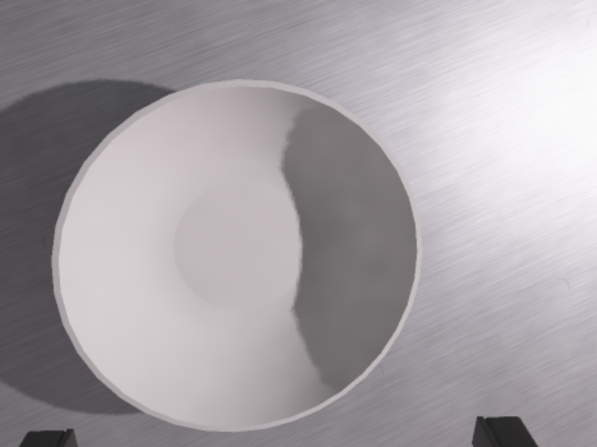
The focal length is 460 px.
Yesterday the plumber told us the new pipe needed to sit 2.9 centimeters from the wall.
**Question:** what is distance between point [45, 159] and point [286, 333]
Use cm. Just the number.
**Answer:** 17

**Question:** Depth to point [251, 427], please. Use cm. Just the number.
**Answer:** 25.8

